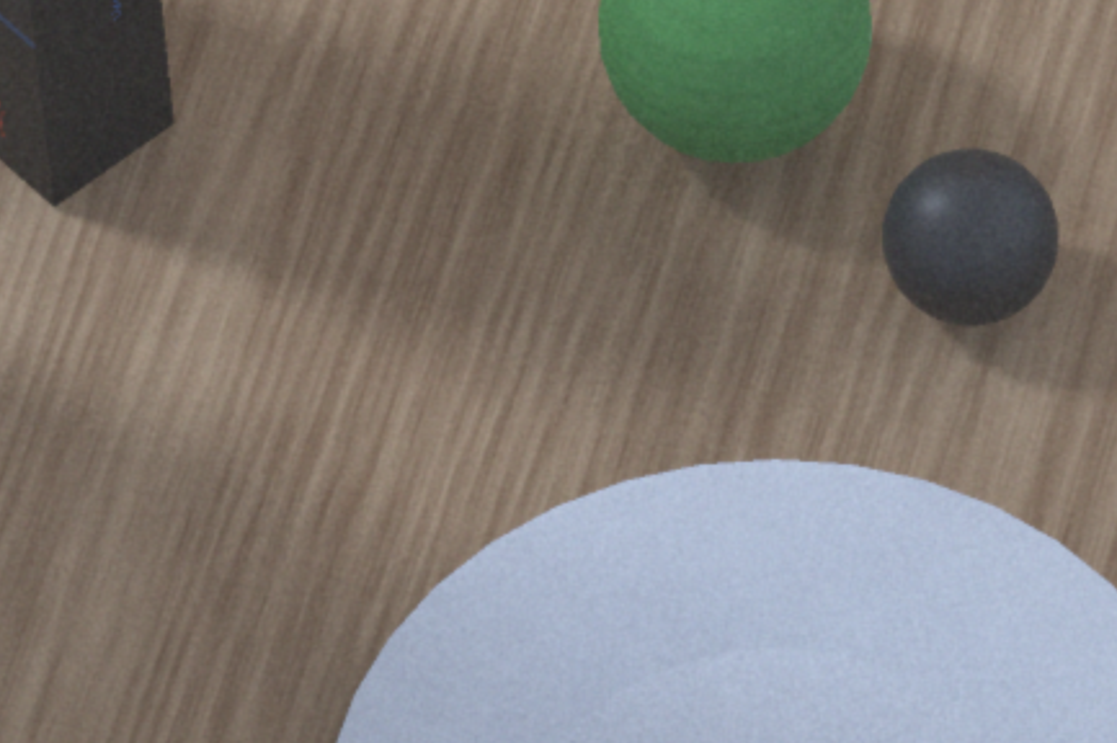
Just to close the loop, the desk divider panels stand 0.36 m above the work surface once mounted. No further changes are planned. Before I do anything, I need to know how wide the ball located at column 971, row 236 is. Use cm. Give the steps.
Depth ≈ 236.4 cm
Endpoints: (883, 237), (1056, 237)
Size in pixels = 1056 - 883 = 173 px
Focal length ≈ 9870 px
Actual size = depth * size in pixels / focal length = 236.4 * 173 / 9870 = 4.1 cm
